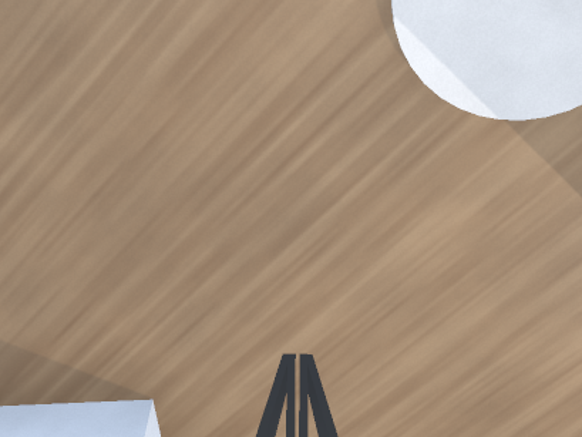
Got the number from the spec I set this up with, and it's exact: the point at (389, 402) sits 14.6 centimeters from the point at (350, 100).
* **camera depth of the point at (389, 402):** 38.1 centimeters
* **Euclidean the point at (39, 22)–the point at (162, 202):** 8 centimeters
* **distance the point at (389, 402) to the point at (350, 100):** 14.6 centimeters
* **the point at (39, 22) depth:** 29.2 centimeters
